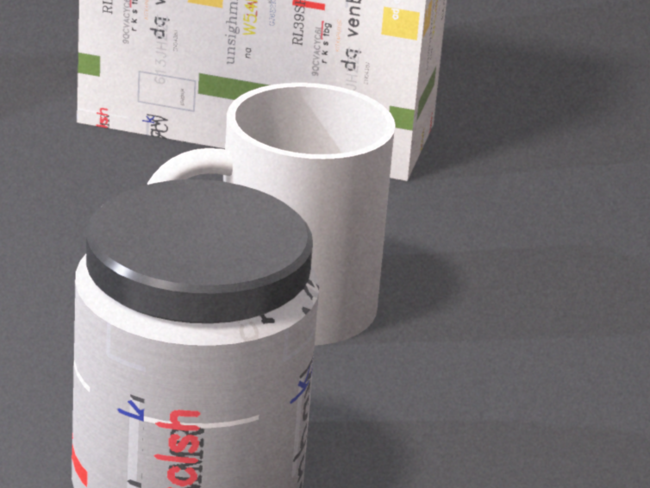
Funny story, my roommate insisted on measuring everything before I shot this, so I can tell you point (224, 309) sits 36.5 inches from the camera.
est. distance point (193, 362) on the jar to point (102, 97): 17.4 inches
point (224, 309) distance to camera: 36.5 inches
